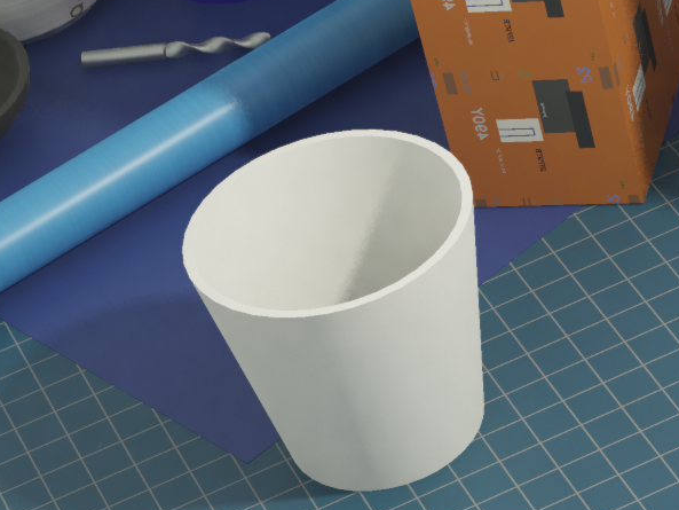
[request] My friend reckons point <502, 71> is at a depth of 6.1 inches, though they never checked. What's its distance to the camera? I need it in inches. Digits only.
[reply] 46.5
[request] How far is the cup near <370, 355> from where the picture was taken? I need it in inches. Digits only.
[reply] 42.6
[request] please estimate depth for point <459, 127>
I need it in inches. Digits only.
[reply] 47.3
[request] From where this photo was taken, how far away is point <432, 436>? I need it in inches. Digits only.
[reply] 43.9
